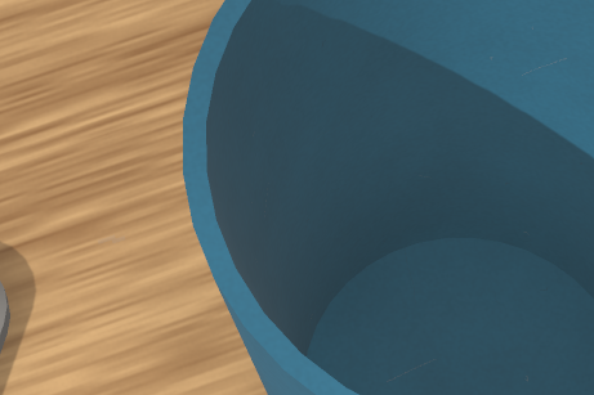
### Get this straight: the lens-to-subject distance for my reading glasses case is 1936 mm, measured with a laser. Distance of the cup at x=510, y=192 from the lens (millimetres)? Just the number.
372

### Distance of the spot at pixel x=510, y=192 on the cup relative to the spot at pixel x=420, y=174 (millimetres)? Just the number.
16

